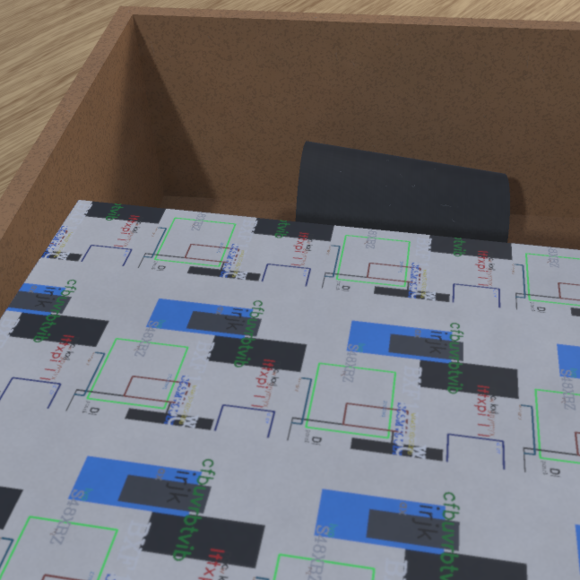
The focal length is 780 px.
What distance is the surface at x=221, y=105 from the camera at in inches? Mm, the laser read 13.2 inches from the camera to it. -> 13.2 inches
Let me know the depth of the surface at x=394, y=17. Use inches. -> 12 inches
